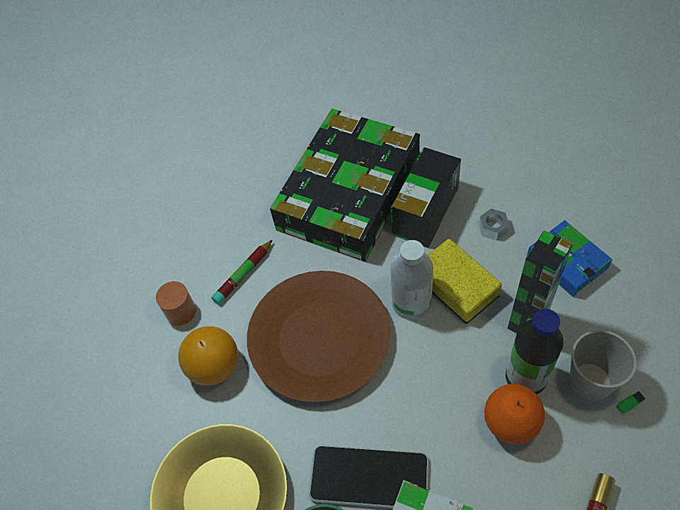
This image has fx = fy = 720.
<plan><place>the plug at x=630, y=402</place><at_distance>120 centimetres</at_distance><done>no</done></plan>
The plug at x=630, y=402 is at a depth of 91 centimetres.
